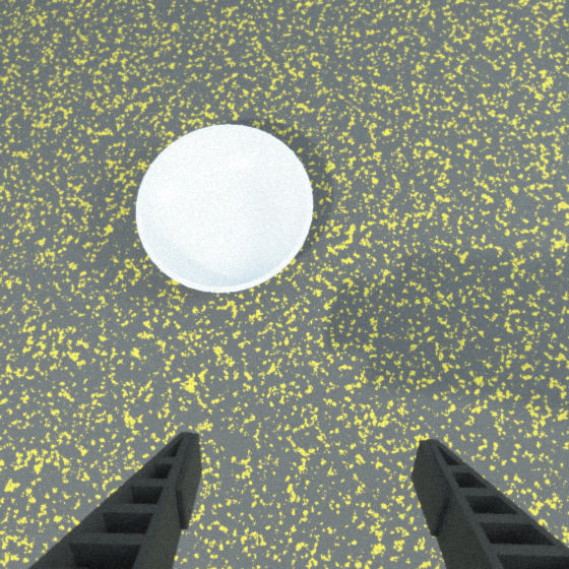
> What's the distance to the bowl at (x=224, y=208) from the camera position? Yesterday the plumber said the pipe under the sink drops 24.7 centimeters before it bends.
It's roughly 23.1 centimeters from the lens.
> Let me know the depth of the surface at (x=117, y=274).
About 23 centimeters.
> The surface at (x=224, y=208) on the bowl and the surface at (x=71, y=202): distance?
Straight line: 10.4 centimeters.
